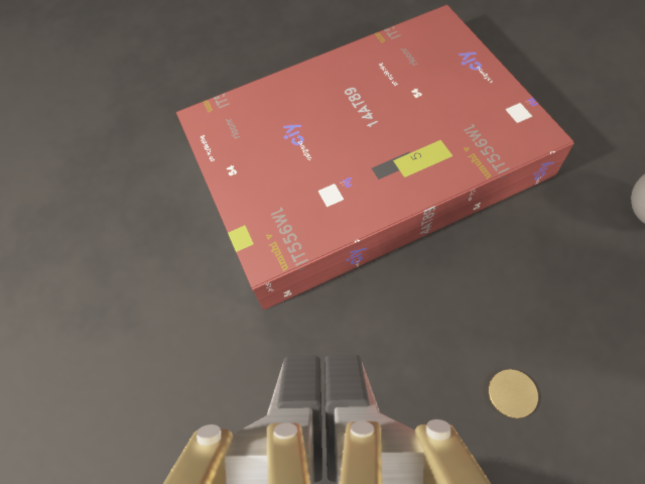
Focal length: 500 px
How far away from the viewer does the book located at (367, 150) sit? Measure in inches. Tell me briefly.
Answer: The book located at (367, 150) is at a depth of 12.5in.
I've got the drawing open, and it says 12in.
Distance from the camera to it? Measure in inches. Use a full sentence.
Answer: The camera is separated from the book located at (367, 150) by 12in.
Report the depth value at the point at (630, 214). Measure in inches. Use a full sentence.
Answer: Relative to the camera, the point at (630, 214) sits at a depth of 12.1in.
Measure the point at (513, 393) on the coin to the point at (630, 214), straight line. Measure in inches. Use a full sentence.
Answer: Measured in 3D, the distance from the point at (513, 393) on the coin to the point at (630, 214) is 5.5in.
